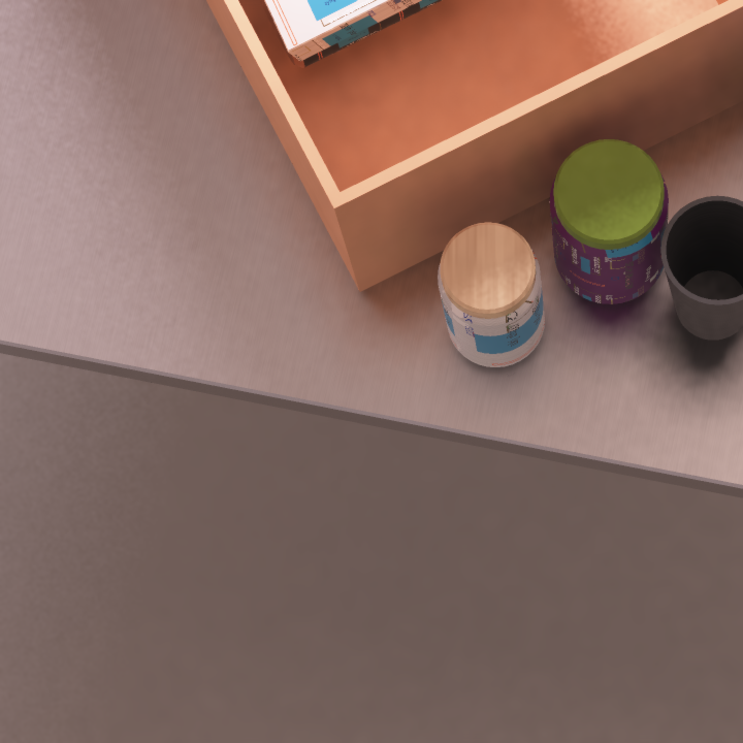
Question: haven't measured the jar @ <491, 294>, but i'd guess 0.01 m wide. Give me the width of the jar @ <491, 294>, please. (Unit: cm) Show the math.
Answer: Distance ≈ 178.6 cm
Edges: (442, 303), (541, 286)
Size in pixels = sqrt((541 - 442)^2 + (303 - 286)^2) = 100 px
Focal length ≈ 3000 px
Actual size = distance * size in pixels / focal length = 178.6 * 100 / 3000 = 6.0 cm
